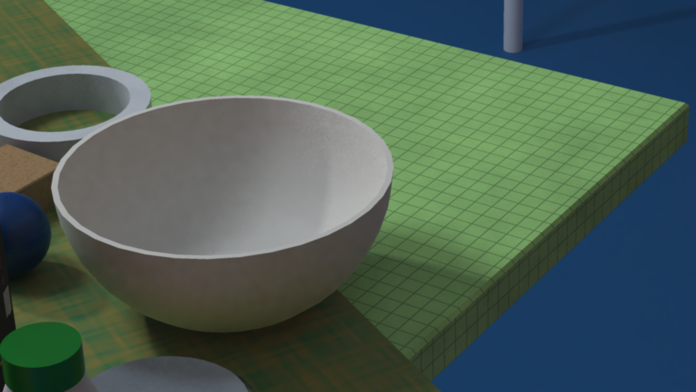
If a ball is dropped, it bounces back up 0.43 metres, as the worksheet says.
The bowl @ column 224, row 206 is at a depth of 0.92 metres.
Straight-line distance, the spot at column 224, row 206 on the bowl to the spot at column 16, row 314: 0.12 metres.
